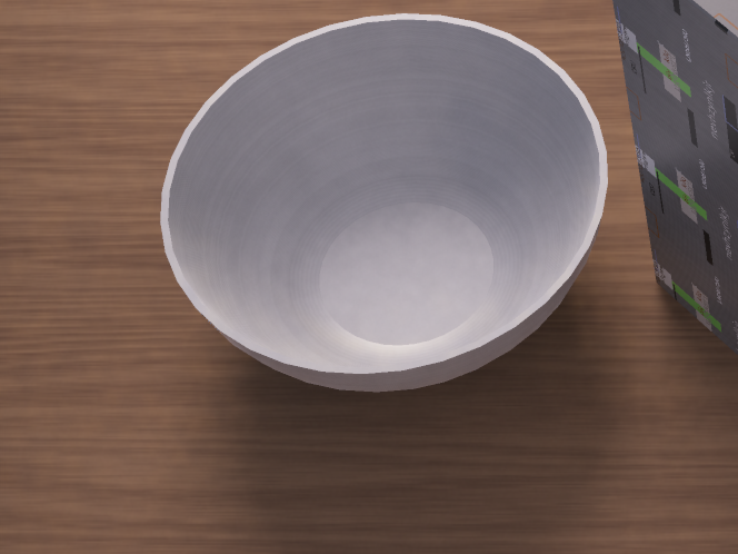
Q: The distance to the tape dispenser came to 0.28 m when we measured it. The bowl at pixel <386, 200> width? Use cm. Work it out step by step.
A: Depth ≈ 125.4 cm
Opposite edges: (161, 202), (604, 202)
Size in the image = 604 - 161 = 443 px
Focal length ≈ 3220 px
Physical size = depth * size in the image / focal length = 125.4 * 443 / 3220 = 17.3 cm
